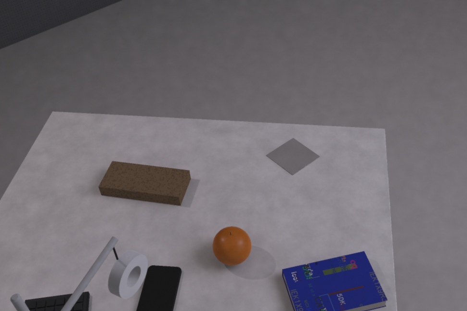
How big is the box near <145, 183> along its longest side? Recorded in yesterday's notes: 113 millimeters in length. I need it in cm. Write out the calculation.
Actual size = 11.3 cm (from the question)
No estimate is needed, so the answer is 11.3 cm.
